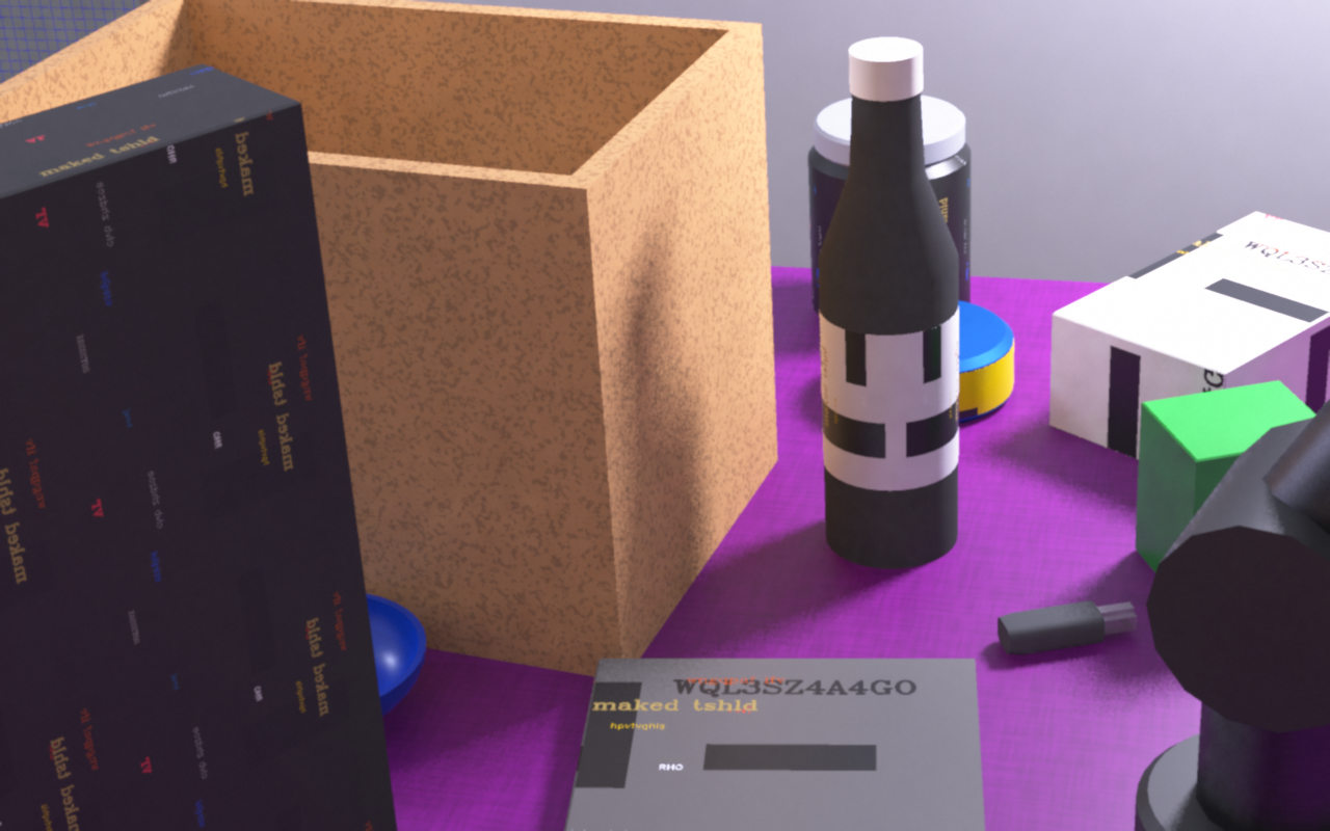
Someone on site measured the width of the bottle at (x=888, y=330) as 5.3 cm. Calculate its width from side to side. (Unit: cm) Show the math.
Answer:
Actual size ≈ 5.3 cm (from the question)
There's nothing to calculate: the width is 5.3 cm.
